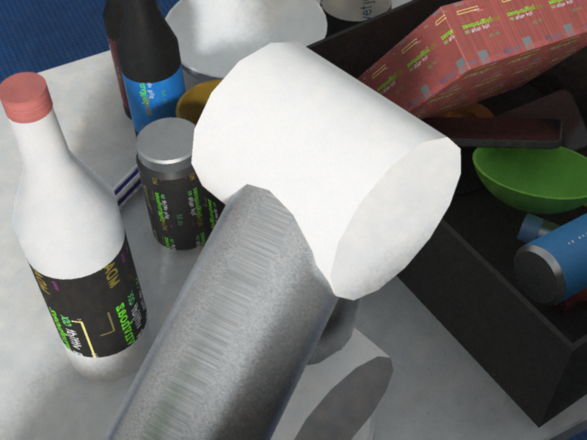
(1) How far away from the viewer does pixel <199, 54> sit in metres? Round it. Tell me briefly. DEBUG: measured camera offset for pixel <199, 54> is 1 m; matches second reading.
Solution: Based on your figure, 1 m.
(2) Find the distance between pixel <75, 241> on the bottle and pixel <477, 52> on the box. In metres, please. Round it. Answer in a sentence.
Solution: It comes to 0.36 m.
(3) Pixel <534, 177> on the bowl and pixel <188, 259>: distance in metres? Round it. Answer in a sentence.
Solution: It comes to 0.34 m.
